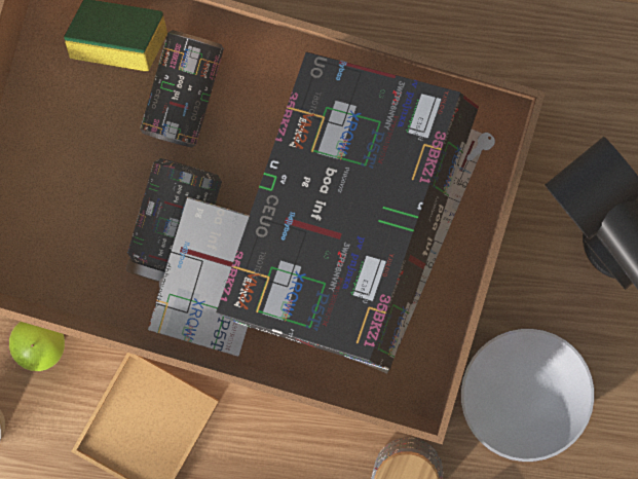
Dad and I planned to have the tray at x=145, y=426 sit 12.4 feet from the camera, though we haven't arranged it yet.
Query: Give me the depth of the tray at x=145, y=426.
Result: I'd say 10.5 feet.
